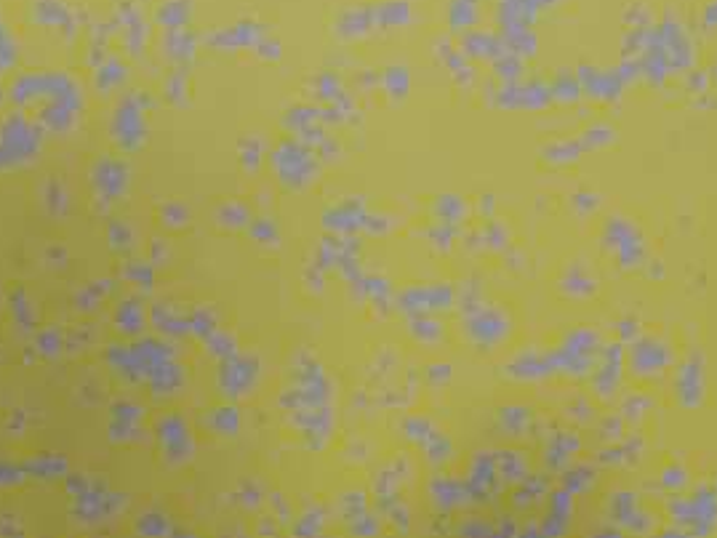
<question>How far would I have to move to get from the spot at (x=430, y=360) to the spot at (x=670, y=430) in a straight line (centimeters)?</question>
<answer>Approx. 4 centimetres</answer>
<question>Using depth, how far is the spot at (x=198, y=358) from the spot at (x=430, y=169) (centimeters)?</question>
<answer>Approx. 4.4 centimetres</answer>
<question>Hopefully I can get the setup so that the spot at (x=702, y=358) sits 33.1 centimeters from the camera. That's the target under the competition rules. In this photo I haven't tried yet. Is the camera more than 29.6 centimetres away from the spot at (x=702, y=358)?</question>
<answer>No</answer>
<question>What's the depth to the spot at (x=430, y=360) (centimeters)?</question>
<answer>Approx. 19 centimetres</answer>
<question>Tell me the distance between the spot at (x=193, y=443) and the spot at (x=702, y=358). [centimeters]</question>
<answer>Approx. 7.9 centimetres</answer>
